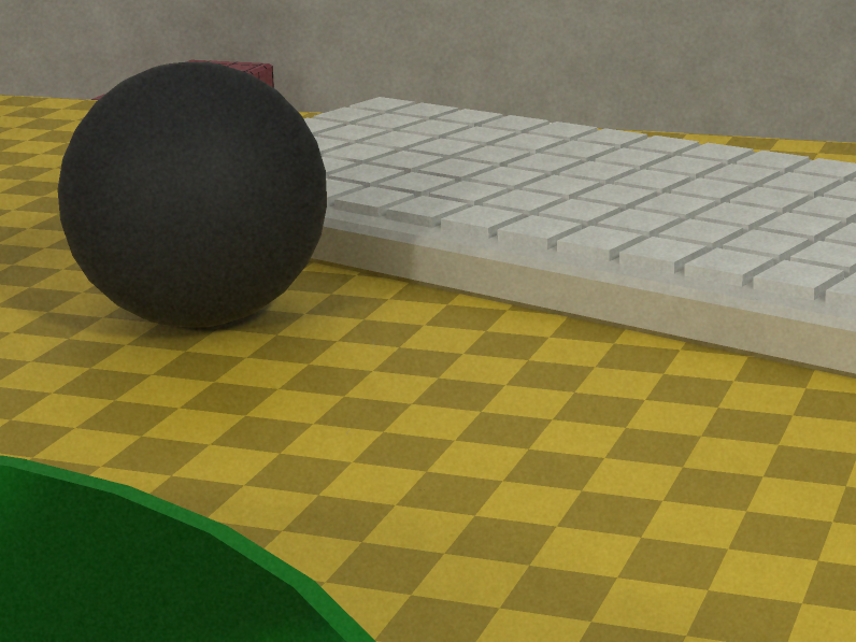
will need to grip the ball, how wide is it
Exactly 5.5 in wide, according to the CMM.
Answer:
The width of the ball is 5.5 in.
